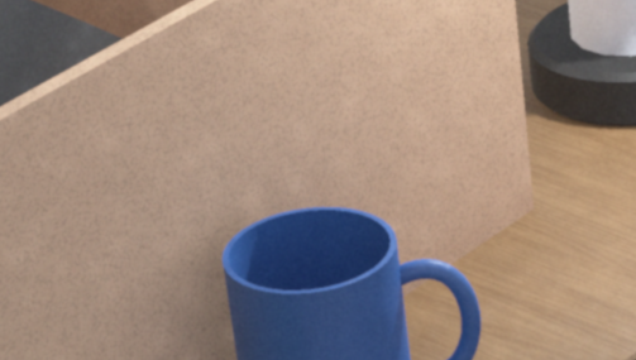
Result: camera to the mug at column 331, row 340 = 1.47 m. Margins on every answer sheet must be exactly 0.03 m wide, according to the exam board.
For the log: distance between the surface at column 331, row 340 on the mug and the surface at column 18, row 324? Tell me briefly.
Straight line: 0.15 m.

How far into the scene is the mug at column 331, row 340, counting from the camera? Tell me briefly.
The depth is 1.47 m.

